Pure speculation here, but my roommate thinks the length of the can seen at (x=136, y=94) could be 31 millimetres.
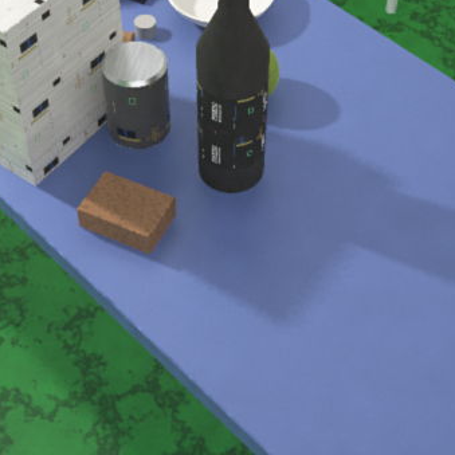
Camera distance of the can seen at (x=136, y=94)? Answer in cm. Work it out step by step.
True size ≈ 12.3 cm
Edges: (132, 41), (139, 147)
Size in pixels = √((139 - 132)² + (147 - 41)²) = 106 px
Focal length ≈ 1000 px
Distance from the camera = focal length · true size / size in pixels = 1000 · 12.3 / 106 = 116.0 cm
